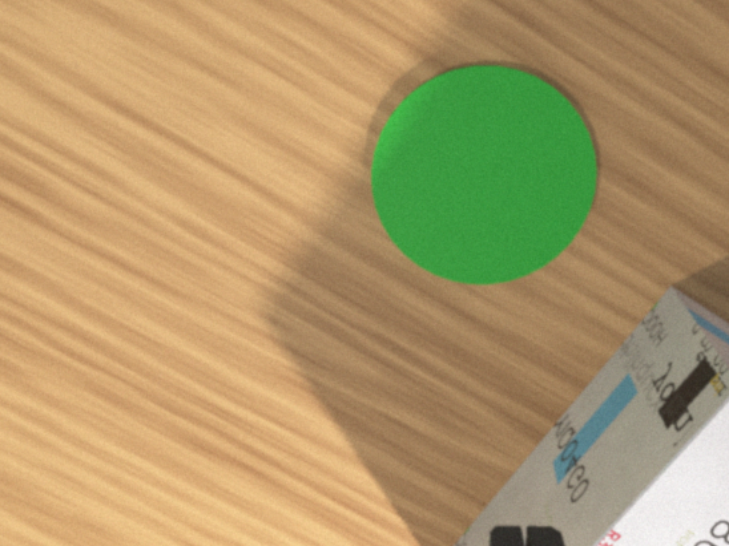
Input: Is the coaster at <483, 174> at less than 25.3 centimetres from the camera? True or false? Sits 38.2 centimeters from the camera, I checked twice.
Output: false
